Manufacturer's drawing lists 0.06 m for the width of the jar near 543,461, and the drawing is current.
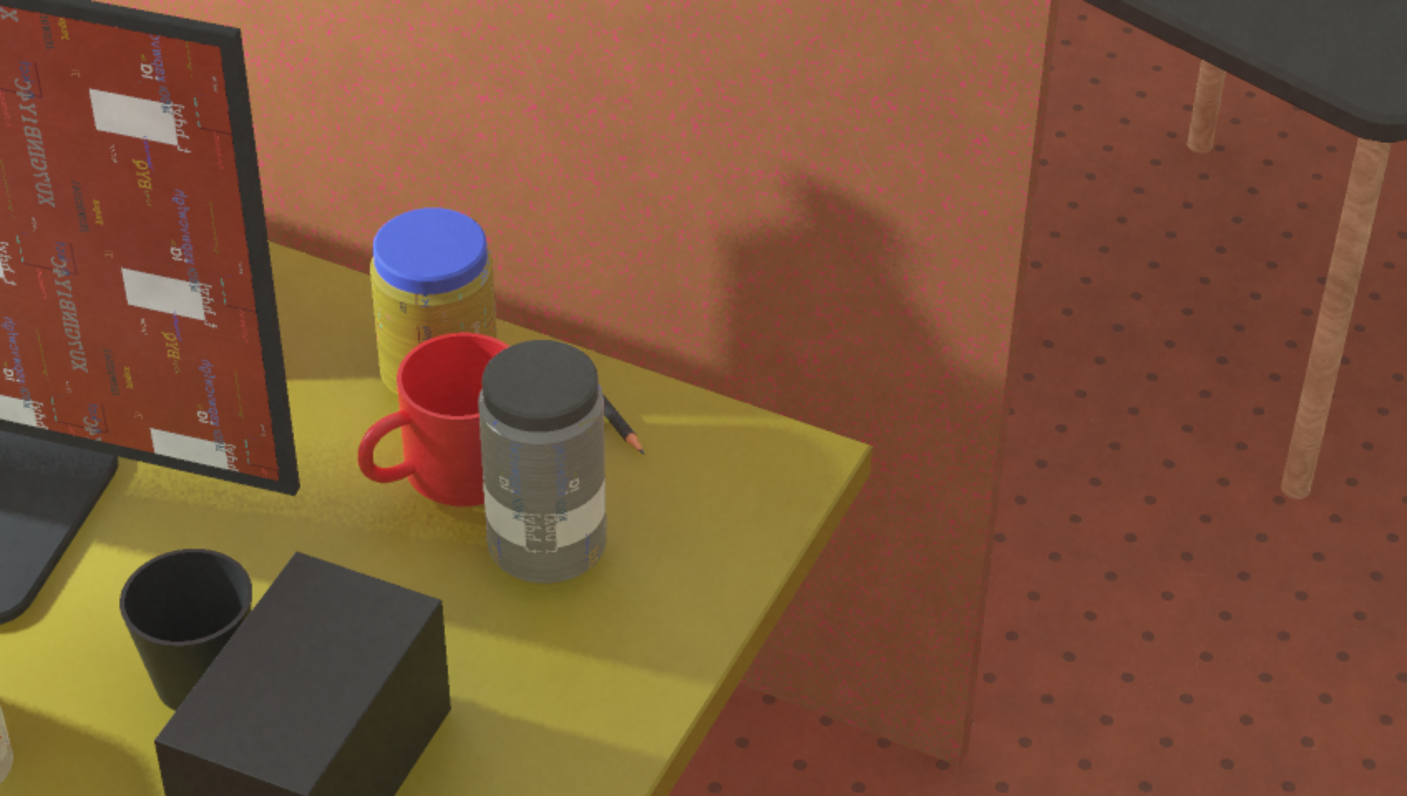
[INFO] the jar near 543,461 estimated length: 0.13 m
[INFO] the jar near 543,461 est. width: 0.06 m
